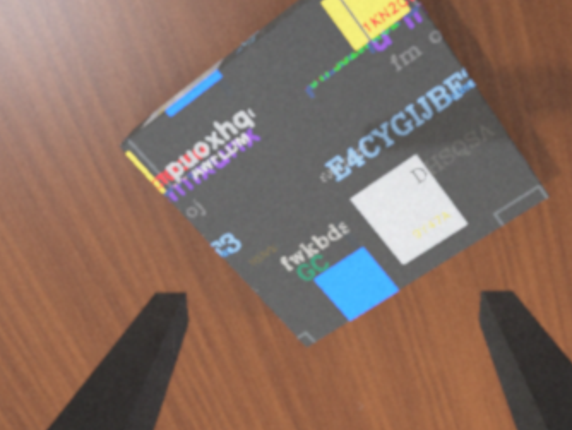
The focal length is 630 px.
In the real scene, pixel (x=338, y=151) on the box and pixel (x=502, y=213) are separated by 7.5 centimeters, point to point.
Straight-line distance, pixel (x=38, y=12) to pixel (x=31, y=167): 6.9 centimeters.
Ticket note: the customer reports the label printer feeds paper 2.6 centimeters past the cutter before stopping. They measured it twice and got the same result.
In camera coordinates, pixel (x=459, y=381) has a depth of 33.2 centimeters.
